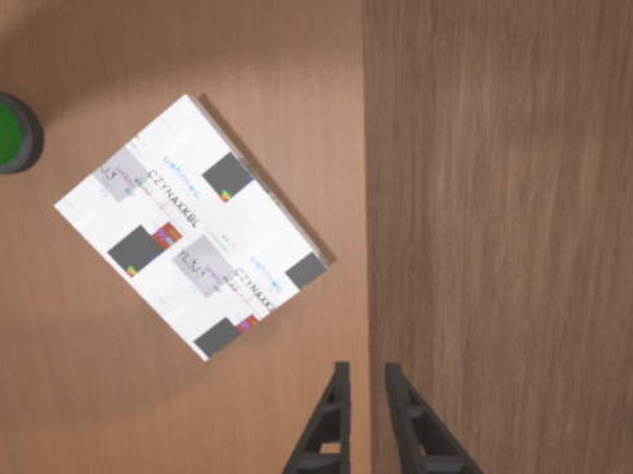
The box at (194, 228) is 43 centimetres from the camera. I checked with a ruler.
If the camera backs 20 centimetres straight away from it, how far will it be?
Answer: 63 centimetres
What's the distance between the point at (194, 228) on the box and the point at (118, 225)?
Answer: 8.6 centimetres
